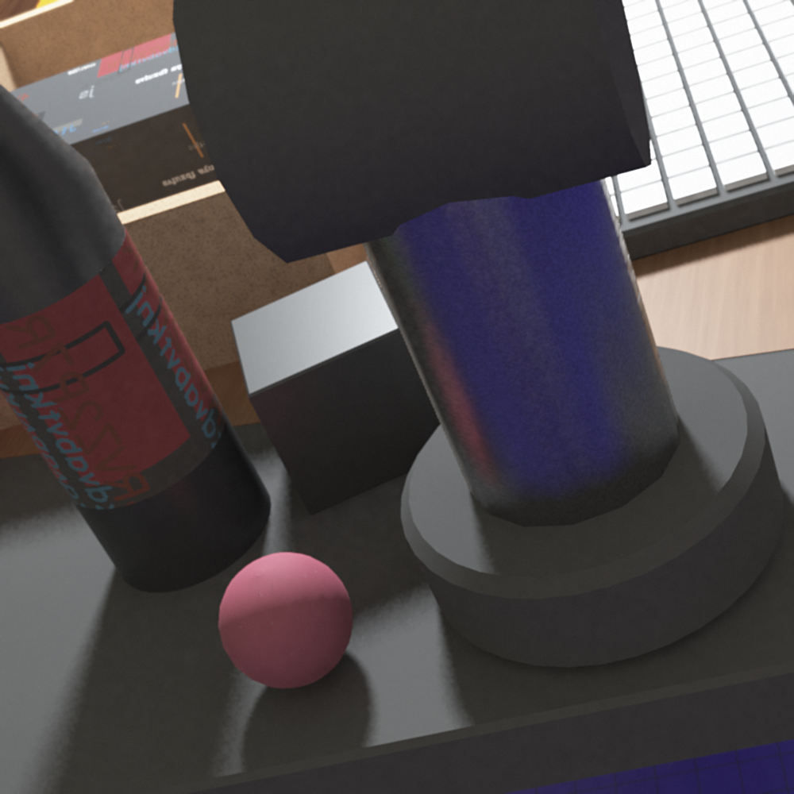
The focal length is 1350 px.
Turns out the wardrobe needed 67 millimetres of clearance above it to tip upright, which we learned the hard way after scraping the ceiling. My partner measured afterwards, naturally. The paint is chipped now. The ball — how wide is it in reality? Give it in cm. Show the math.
Distance from the camera ≈ 38.9 cm
Edges: (238, 667), (334, 572)
Span in pixels = √((334 − 238)² + (667 − 572)²) = 135 px
Actual span = distance from the camera × span in pixels / focal length = 38.9 × 135 / 1350 = 3.9 cm
